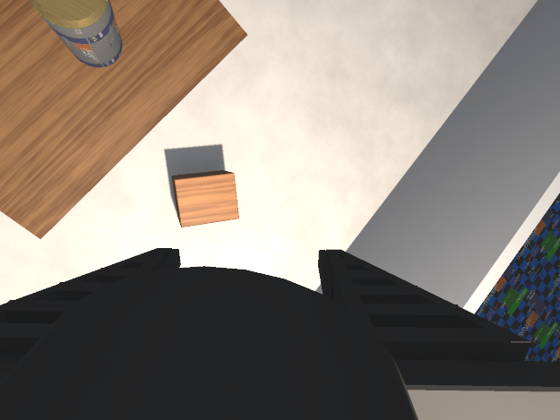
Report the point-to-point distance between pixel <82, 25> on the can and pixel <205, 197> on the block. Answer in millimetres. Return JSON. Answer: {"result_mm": 179}
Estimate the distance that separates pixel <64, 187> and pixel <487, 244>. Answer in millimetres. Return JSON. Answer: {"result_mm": 494}
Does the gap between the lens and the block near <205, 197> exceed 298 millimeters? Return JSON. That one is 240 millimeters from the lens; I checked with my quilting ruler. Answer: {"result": false}
